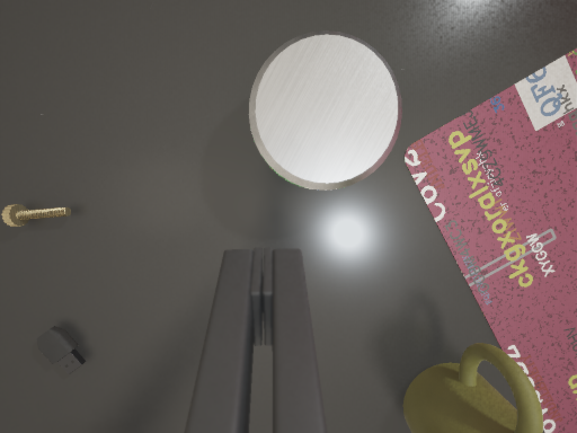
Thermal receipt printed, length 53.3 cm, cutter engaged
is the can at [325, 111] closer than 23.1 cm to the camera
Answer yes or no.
yes
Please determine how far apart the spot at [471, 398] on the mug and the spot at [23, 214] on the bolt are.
about 30.4 cm
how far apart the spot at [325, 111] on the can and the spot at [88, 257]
about 18.3 cm
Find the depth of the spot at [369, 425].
about 21.2 cm
